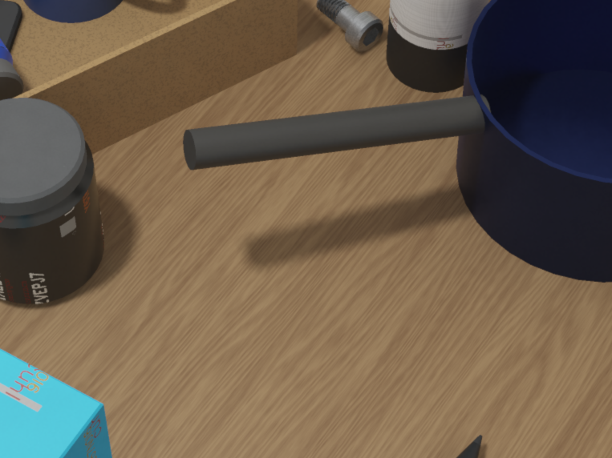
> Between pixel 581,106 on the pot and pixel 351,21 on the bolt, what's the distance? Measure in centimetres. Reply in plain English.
About 15 cm, straight-line.
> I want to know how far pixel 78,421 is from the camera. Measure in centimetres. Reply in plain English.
Roughly 55 cm from the viewpoint.
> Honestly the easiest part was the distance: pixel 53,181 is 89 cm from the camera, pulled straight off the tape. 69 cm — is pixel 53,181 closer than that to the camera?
no
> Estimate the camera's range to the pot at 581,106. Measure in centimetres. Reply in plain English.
105 cm.
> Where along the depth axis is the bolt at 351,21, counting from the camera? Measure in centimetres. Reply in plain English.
It's 107 cm away.
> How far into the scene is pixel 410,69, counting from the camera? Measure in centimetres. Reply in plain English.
That's 105 cm.
